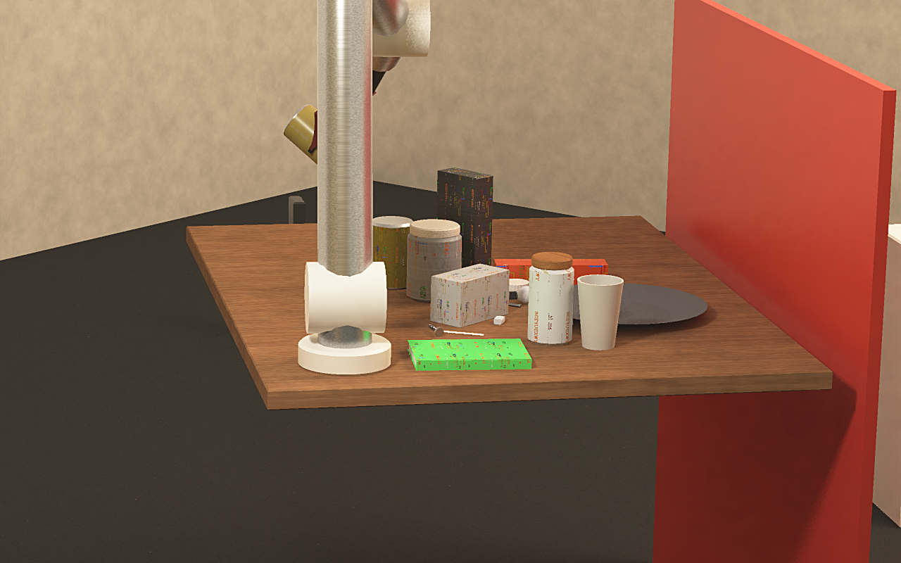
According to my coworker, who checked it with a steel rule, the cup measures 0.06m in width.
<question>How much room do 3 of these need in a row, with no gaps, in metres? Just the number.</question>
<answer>0.18</answer>
